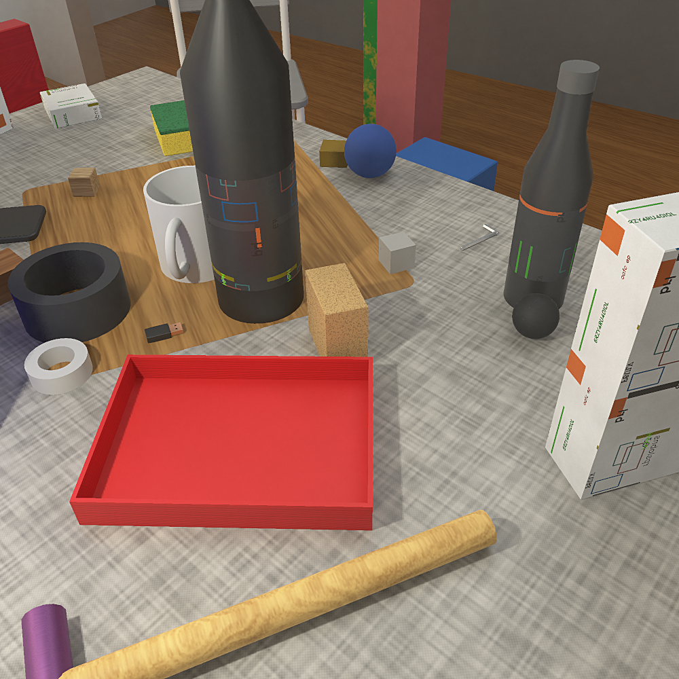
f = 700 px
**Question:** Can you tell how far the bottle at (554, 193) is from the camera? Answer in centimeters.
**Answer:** 60.3 cm.

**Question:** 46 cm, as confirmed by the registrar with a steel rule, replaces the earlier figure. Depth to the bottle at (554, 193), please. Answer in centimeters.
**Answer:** 46 cm.

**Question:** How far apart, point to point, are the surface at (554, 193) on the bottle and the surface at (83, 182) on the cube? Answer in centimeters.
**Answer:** 43.9 cm.

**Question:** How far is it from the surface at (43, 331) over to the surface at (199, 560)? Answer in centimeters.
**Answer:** 22.6 cm.

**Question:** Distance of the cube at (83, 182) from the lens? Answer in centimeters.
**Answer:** 66.4 cm.

